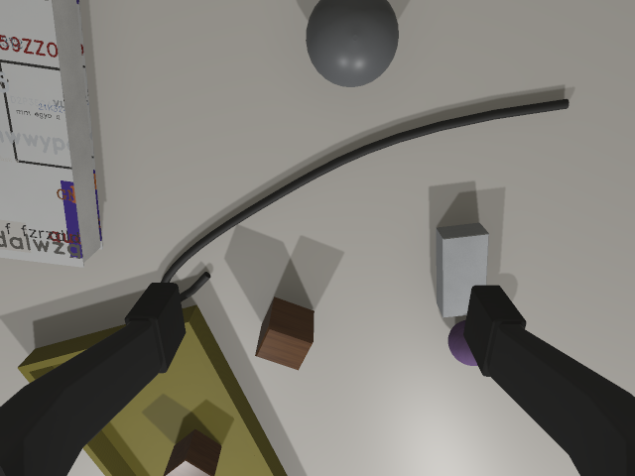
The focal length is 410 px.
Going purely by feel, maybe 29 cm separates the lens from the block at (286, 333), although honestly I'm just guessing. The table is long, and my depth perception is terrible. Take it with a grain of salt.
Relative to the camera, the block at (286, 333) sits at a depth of 33 cm.
